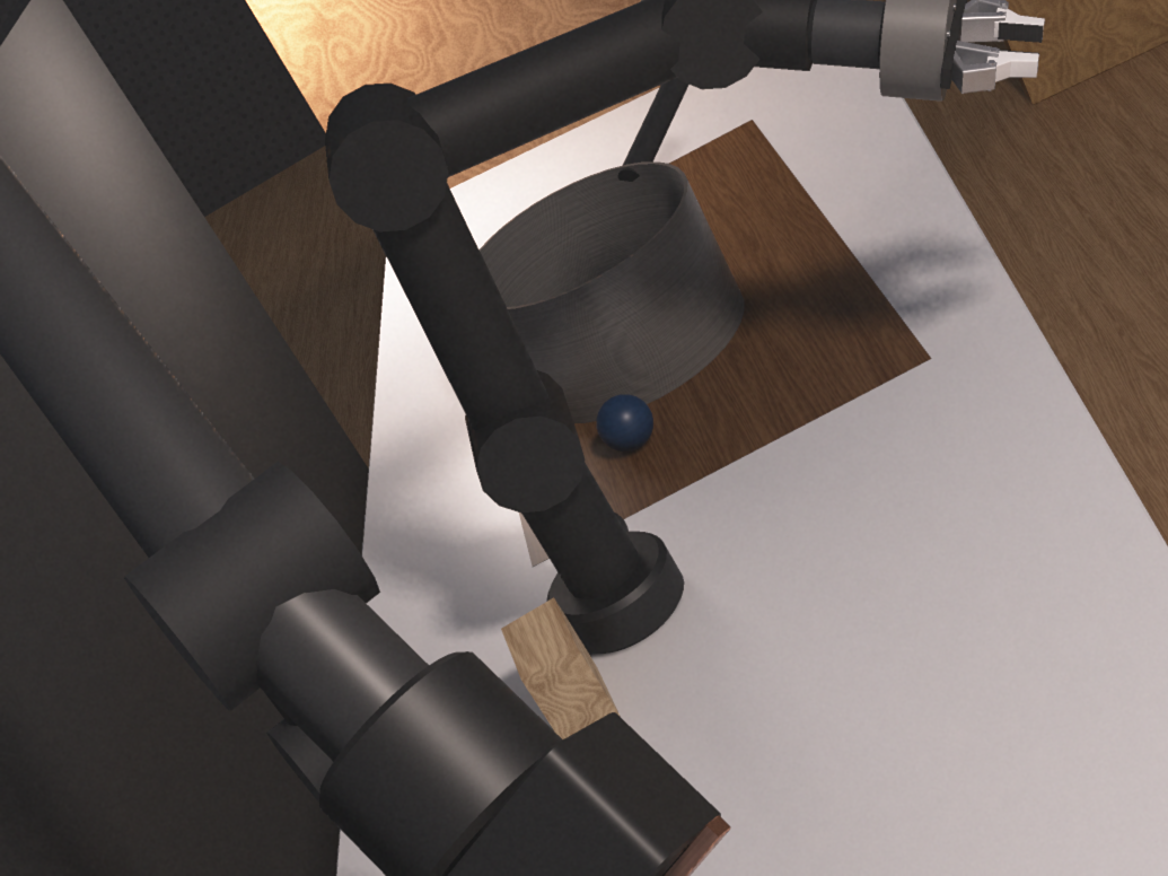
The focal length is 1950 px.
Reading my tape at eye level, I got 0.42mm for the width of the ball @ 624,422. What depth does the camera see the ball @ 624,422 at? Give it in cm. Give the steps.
0.42mm can't be right, so I'll go by the picture.
True span ≈ 4.1 cm
Opposite edges: (597, 422), (652, 422)
Span in the image = 652 − 597 = 55 px
Depth = focal length × true span ÷ span in the image = 1950 × 4.1 ÷ 55 = 145.4 cm
